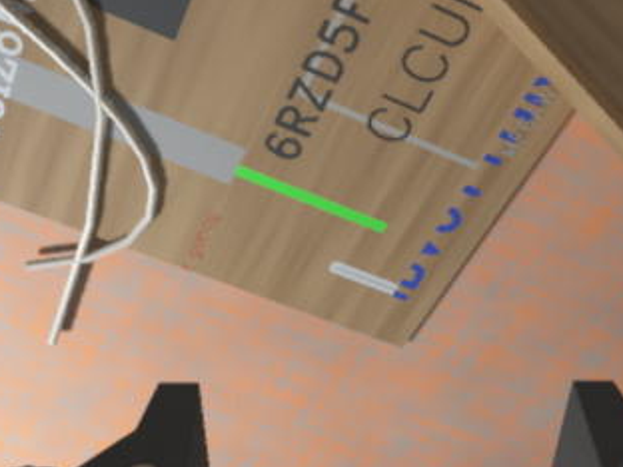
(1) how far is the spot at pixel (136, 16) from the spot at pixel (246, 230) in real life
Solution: 8.6 centimetres.
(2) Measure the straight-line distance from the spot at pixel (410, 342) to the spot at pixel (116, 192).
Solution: 12.7 centimetres.
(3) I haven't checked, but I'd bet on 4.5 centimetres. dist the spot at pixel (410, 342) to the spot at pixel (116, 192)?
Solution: 12.7 centimetres.
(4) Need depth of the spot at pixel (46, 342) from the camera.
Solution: 34.6 centimetres.
